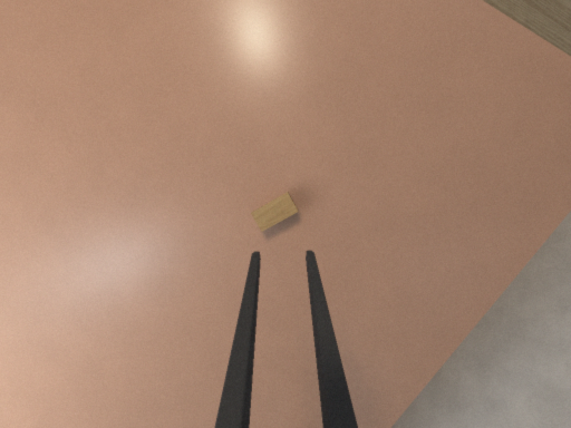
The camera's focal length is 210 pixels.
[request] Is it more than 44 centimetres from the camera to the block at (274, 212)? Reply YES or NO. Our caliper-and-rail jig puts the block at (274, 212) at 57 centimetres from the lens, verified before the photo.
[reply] YES.
